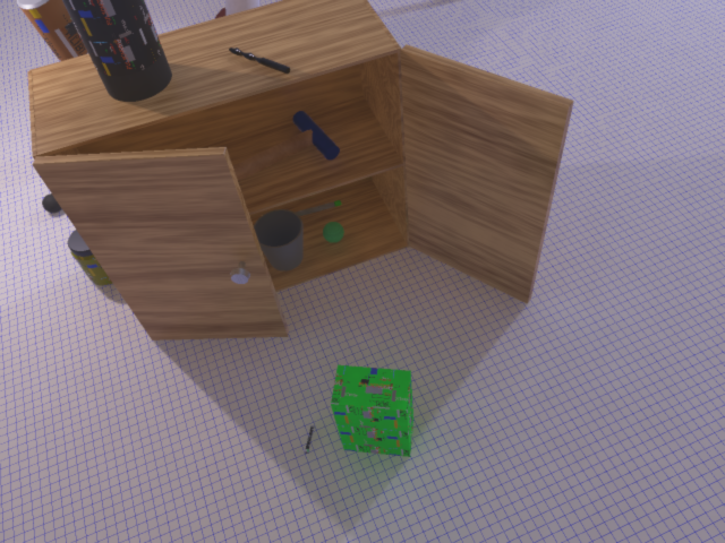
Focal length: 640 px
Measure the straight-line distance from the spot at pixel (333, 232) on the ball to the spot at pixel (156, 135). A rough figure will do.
The 3D distance between the spot at pixel (333, 232) on the ball and the spot at pixel (156, 135) comes to 14 in.

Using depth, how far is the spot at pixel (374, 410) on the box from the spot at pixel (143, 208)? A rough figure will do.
Between the spot at pixel (374, 410) on the box and the spot at pixel (143, 208), the distance is 16 in.

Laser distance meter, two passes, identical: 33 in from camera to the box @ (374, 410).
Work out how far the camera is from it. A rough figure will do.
The camera depth at the box @ (374, 410) is 33 in.

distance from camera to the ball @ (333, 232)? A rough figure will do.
Seen from the camera, the ball @ (333, 232) lies at a depth of 47 in.

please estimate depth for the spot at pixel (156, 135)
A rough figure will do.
The z-distance from the camera to the spot at pixel (156, 135) is 42 in.

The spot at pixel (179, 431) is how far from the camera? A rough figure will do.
The range from the camera to the spot at pixel (179, 431) is 40 in.

